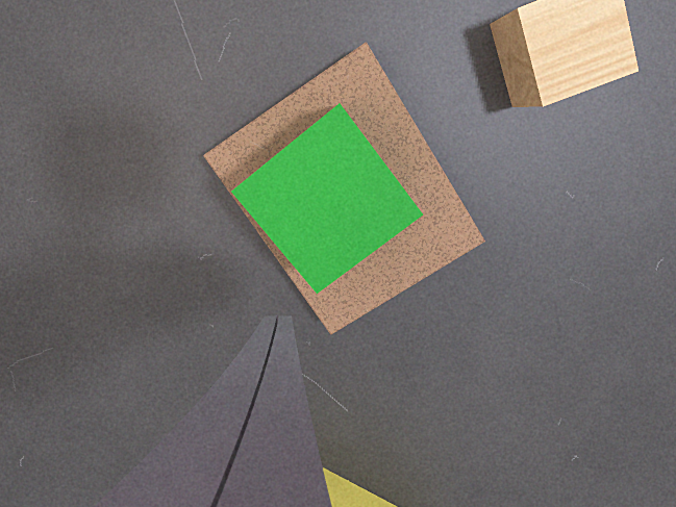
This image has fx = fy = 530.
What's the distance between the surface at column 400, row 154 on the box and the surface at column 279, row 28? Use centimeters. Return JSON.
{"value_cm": 8.1}
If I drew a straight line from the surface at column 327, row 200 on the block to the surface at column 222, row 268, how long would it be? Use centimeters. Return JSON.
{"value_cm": 10.5}
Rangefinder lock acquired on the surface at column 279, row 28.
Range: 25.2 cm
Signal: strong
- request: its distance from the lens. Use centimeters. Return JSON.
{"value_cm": 25.2}
